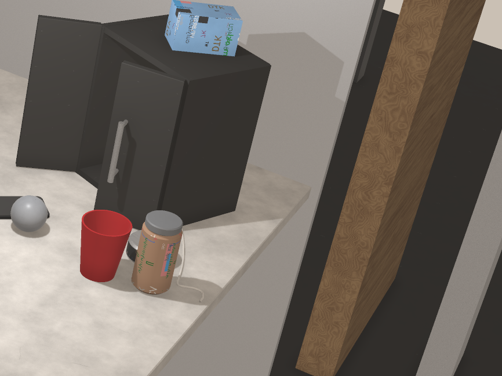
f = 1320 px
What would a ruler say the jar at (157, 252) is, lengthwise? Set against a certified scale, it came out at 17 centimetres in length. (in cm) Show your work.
Actual span = 17.0 cm, as given
Answer: 17.0 cm
